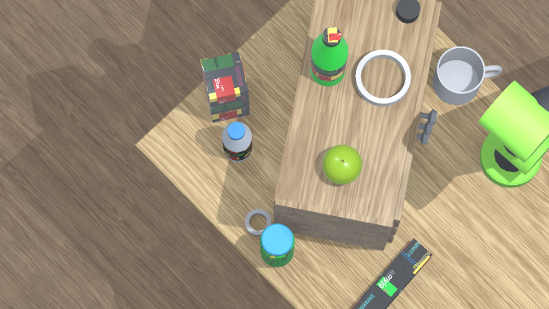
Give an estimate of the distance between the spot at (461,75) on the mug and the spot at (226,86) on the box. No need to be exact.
0.5 m
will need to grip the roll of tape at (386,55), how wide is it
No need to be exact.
0.1 m
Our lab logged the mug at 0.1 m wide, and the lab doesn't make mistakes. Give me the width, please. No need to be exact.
0.1 m
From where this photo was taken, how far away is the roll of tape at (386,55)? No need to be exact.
3.3 m
